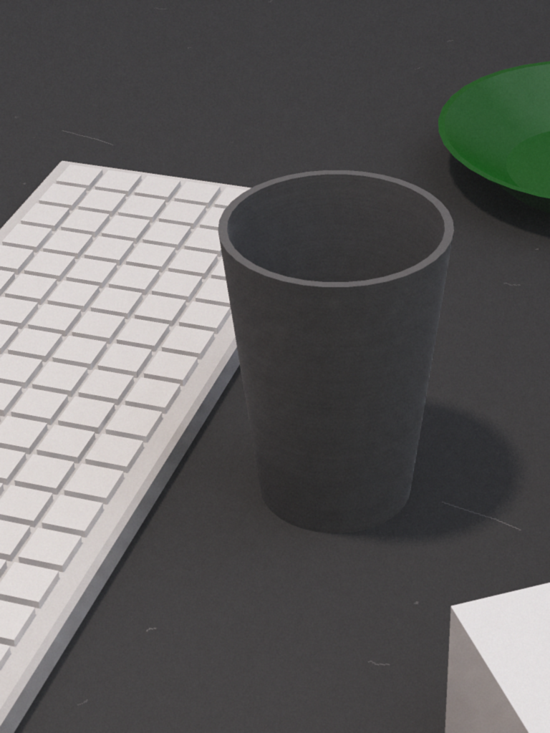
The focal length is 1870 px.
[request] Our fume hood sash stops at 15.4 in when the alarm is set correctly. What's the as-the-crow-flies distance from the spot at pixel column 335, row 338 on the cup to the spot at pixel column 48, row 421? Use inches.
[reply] About 5.5 in apart.
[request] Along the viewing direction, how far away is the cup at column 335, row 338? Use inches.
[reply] It's about 23.7 in away.
